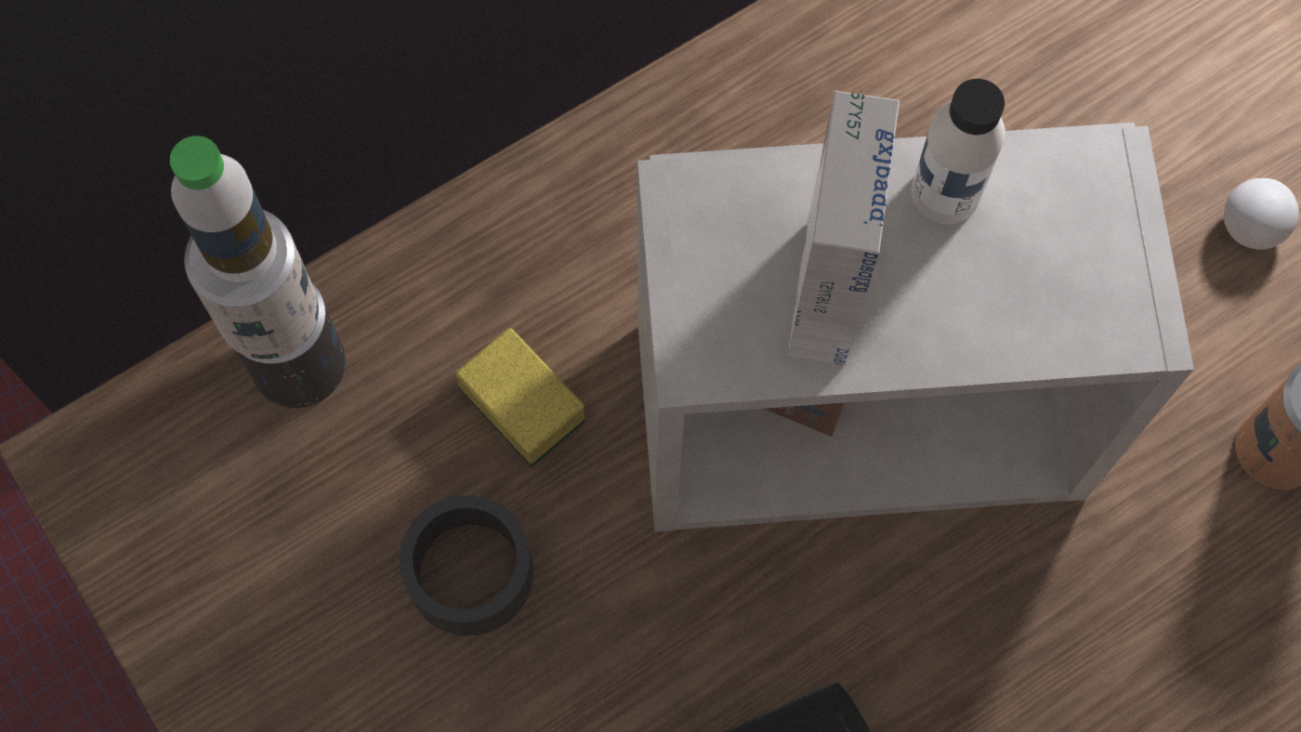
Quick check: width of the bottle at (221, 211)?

Around 0.047 m, I'd say.

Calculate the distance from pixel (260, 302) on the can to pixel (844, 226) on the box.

Just about 0.448 m.

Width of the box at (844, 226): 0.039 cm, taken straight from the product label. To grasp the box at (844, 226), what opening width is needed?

About 0.039 m, going by the photo. Is 0.039 cm a typo?

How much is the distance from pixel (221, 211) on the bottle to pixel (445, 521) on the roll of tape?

About 0.34 m apart.

